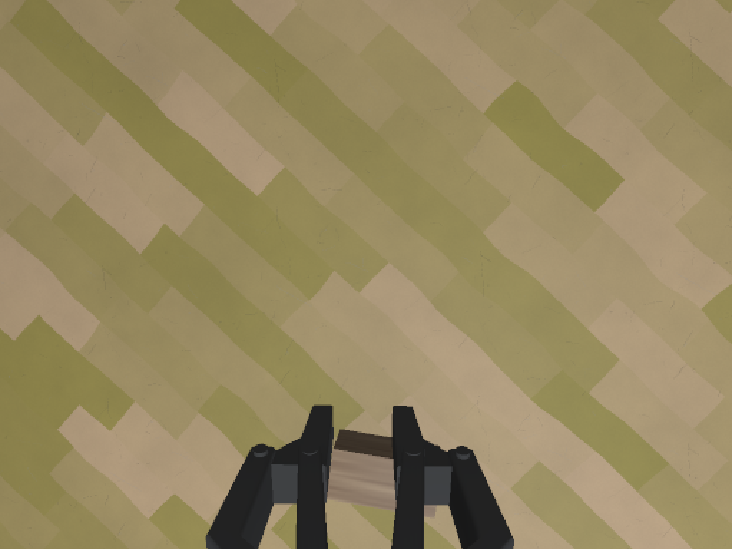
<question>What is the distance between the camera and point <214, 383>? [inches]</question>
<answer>12 inches</answer>
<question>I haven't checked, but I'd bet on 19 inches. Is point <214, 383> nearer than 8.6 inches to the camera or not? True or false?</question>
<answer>false</answer>
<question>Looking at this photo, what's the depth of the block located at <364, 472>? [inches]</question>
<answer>10.7 inches</answer>
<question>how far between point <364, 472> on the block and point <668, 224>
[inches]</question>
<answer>8.1 inches</answer>
